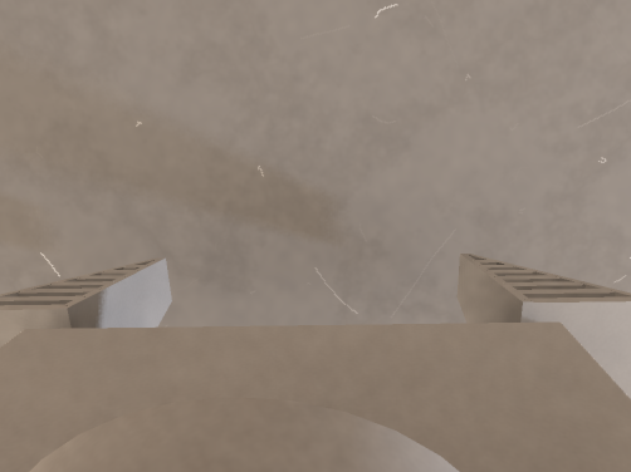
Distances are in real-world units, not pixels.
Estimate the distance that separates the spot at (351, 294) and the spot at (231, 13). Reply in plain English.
The vector from the spot at (351, 294) to the spot at (231, 13) has a length of 11.5 centimeters.
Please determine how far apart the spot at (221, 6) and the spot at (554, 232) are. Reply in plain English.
A string stretched from the spot at (221, 6) to the spot at (554, 232) would measure 15.1 centimeters.
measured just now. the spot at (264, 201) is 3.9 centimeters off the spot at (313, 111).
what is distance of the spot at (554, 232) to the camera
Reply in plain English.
The camera depth at the spot at (554, 232) is 17.6 centimeters.
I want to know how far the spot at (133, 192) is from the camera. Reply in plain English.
The camera sees the spot at (133, 192) at a depth of 18 centimeters.
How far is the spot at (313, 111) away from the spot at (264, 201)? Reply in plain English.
From the spot at (313, 111) to the spot at (264, 201) it is 3.9 centimeters.
